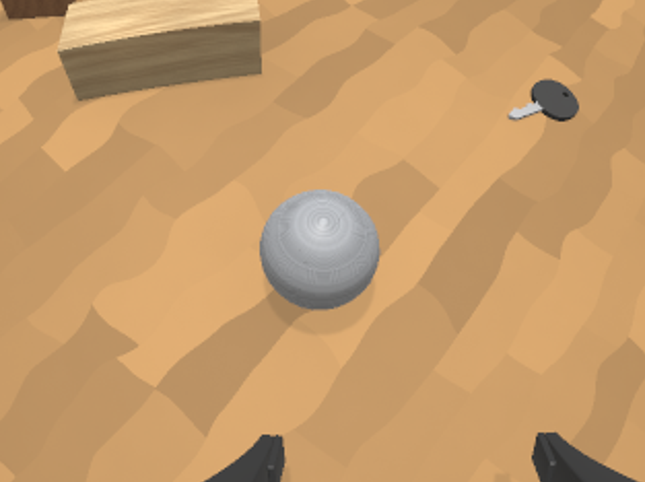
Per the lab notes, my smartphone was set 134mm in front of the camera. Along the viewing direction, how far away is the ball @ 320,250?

~161mm

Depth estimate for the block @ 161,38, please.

~212mm

